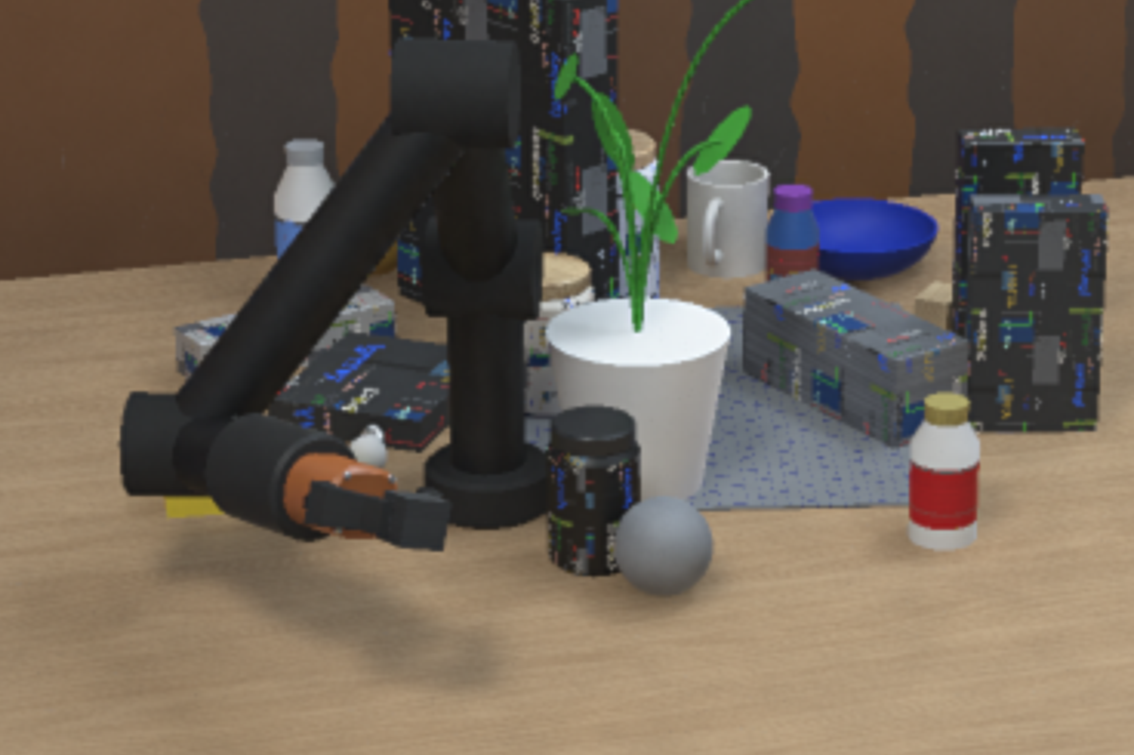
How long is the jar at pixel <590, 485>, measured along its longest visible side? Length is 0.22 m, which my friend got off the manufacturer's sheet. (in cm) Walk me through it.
Physical size ~ 22.0 cm (given)
Answer: 22.0 cm
